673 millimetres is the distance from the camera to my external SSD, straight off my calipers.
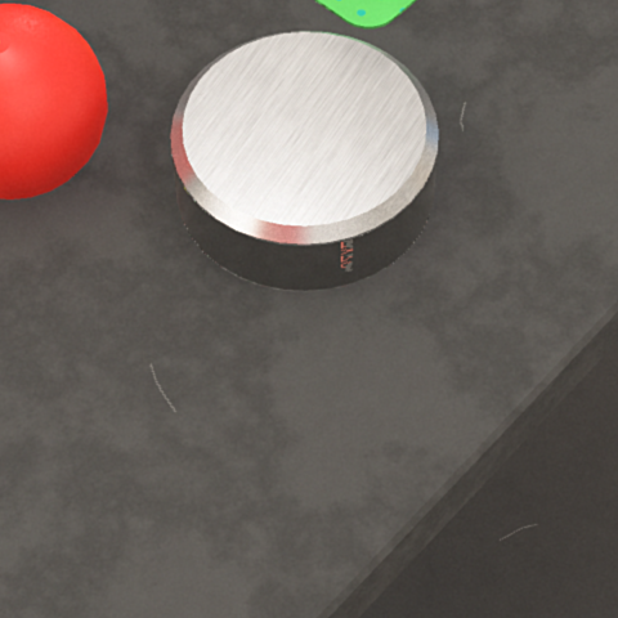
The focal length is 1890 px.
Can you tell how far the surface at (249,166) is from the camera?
590 millimetres, roughly.
